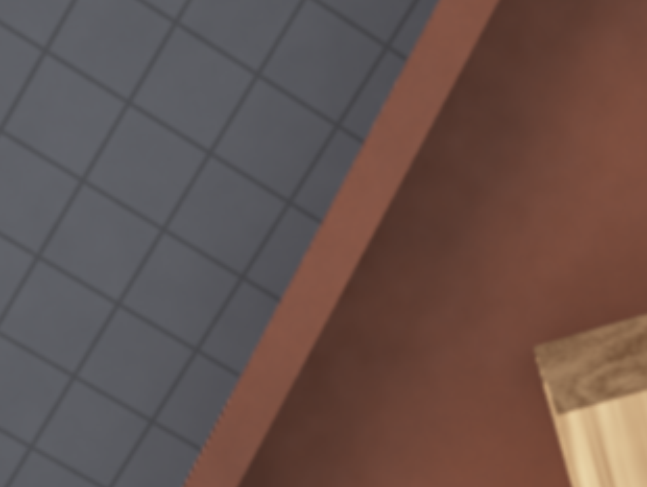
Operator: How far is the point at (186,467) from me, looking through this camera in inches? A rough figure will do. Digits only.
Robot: 7
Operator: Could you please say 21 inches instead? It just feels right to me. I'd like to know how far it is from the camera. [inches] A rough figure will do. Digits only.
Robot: 7
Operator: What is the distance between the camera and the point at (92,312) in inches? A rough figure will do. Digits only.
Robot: 7
